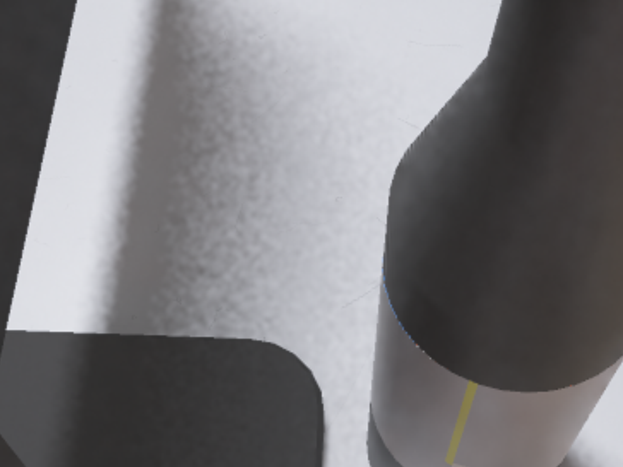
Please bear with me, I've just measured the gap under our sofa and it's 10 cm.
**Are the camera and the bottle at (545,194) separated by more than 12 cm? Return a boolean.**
true

